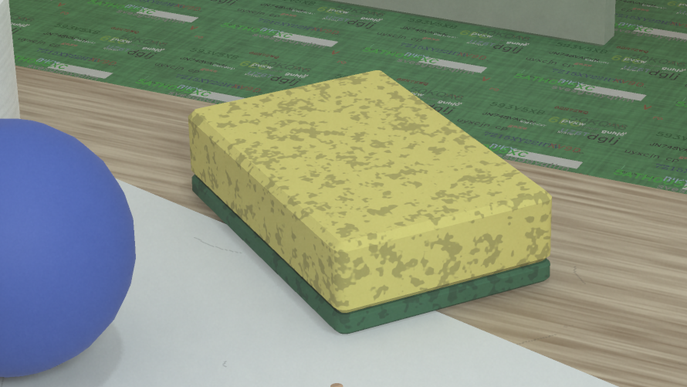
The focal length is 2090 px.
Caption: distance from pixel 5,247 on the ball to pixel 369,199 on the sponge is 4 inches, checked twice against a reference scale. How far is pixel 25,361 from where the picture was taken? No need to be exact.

19 inches from the camera.

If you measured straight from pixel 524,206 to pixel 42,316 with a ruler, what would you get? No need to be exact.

It comes to 5 inches.

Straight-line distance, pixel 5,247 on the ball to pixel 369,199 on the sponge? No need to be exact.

Straight line: 4 inches.

